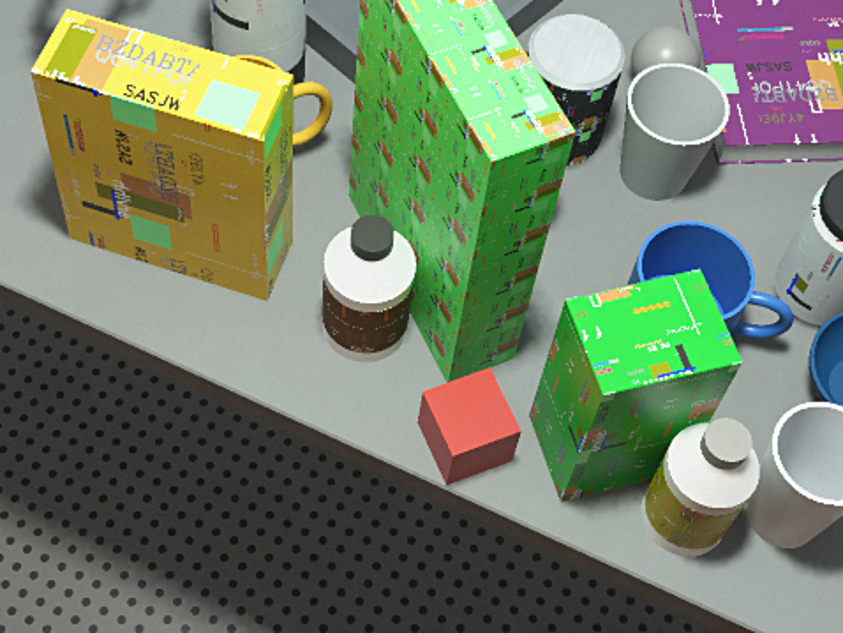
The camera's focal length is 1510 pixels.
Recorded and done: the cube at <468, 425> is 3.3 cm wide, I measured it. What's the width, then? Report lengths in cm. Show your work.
Real span ≈ 3.3 cm (as stated)
No estimate is needed, so the answer is 3.3 cm.
